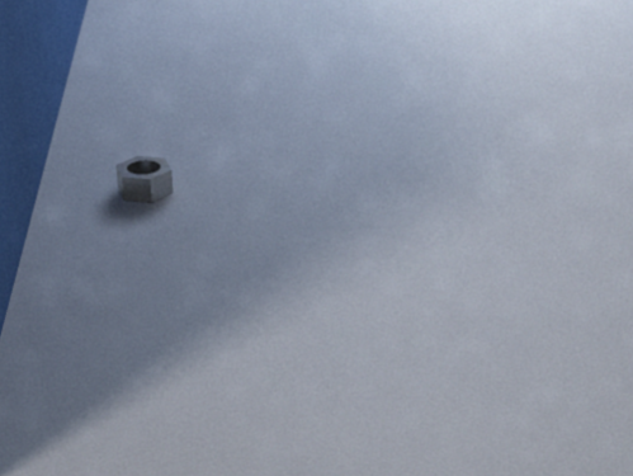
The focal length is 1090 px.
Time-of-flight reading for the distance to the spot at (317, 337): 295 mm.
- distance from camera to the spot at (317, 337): 295 mm.
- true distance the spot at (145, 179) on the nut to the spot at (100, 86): 113 mm.
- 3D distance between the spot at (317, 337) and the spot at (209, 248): 59 mm.
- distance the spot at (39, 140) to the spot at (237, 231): 85 mm.
